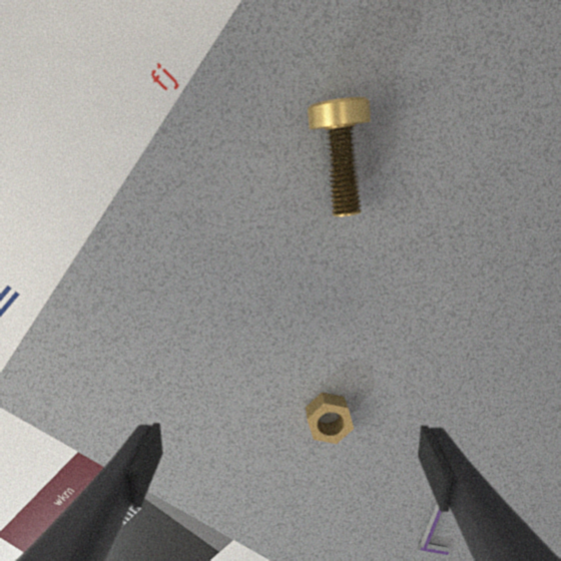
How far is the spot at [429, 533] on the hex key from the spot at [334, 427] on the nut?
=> About 8.2 cm.
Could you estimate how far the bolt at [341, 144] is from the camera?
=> About 16.2 cm.
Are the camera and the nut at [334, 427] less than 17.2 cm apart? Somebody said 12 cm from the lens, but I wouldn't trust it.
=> Nope.
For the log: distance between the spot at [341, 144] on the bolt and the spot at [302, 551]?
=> About 20.6 cm.
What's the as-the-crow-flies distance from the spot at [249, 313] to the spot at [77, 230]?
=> About 8 cm.
